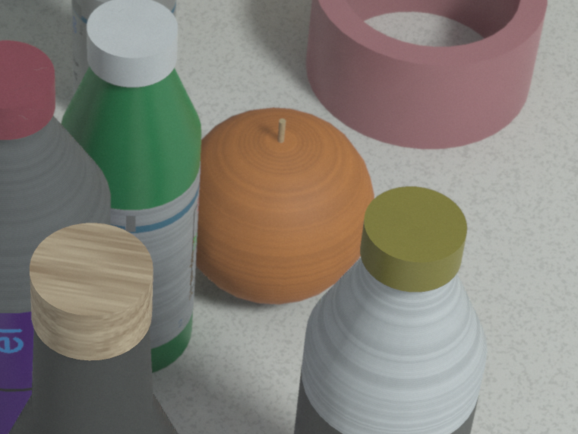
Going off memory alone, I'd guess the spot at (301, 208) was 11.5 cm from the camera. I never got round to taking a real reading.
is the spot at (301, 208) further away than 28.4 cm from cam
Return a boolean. true
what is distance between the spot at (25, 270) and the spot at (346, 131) 26.2 cm
